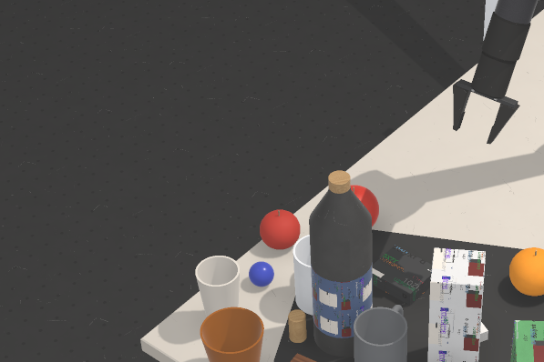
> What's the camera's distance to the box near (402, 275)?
It's about 2.19 m away.
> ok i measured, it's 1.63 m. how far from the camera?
1.63 m from the camera.
